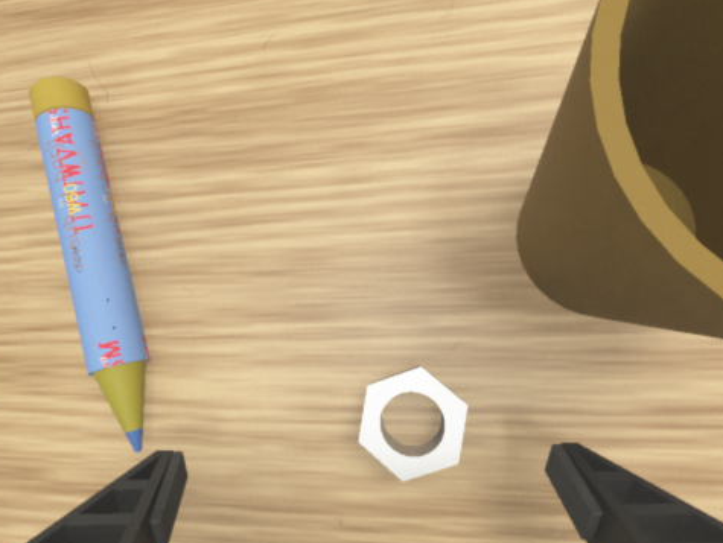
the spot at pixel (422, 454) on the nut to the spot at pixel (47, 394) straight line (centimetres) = 12.3
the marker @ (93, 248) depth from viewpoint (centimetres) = 13.4
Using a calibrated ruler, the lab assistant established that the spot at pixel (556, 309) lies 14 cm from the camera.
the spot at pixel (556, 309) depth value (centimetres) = 14
